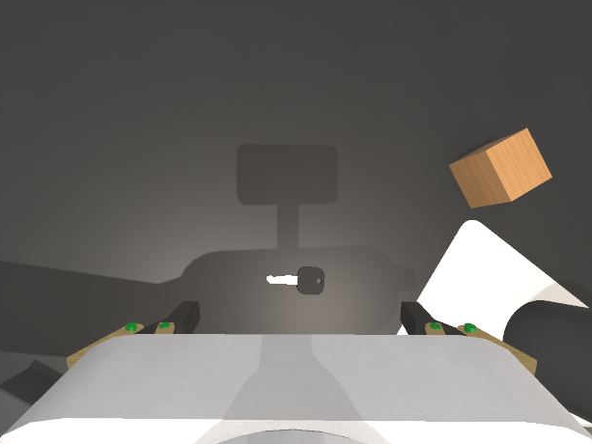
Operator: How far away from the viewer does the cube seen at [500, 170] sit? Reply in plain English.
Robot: The distance between the lens and the cube seen at [500, 170] is 9 inches.
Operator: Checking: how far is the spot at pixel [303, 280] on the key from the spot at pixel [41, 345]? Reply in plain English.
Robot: The segment joining the spot at pixel [303, 280] on the key and the spot at pixel [41, 345] has a length of 6.9 inches.
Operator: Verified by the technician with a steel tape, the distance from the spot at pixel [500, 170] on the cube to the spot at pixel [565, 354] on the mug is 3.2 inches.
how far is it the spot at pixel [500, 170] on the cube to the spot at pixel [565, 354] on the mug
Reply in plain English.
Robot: The distance from the spot at pixel [500, 170] on the cube to the spot at pixel [565, 354] on the mug is 3.2 inches.
